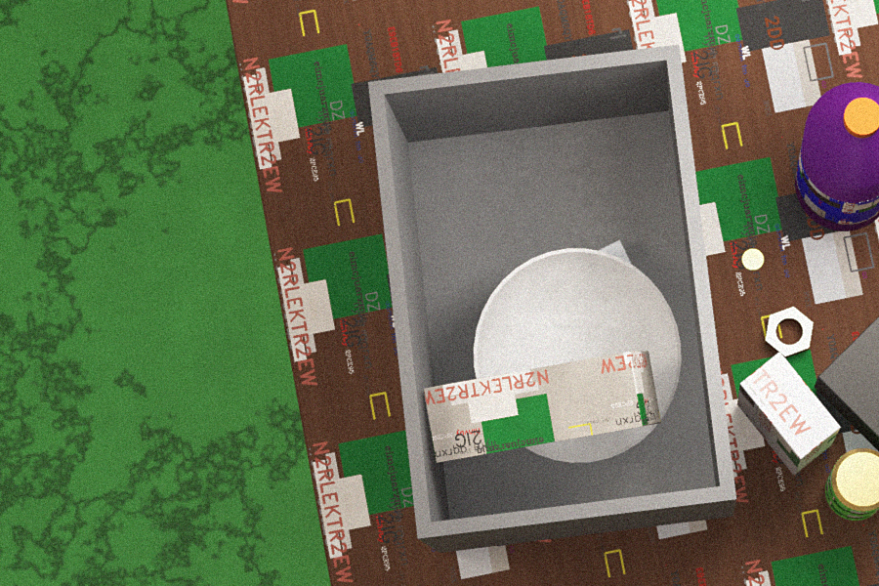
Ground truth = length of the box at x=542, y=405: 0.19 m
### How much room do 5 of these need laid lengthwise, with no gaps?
0.95 m

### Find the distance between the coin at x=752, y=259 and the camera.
around 2.75 m

